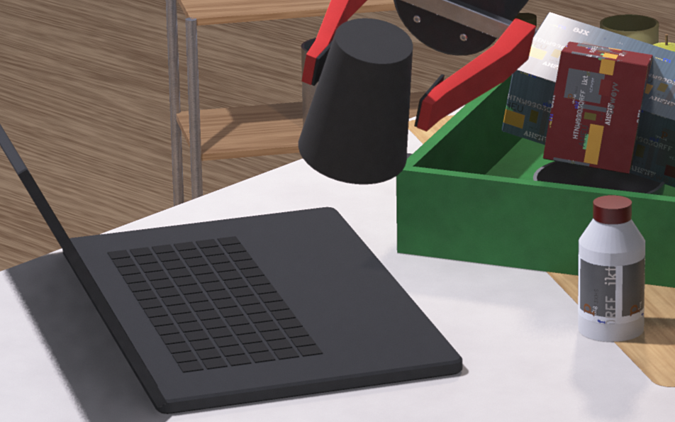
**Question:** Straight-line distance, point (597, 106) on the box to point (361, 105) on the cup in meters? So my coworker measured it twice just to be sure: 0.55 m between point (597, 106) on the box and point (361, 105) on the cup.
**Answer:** 0.55 m.

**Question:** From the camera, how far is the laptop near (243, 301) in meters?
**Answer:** 1.96 m.

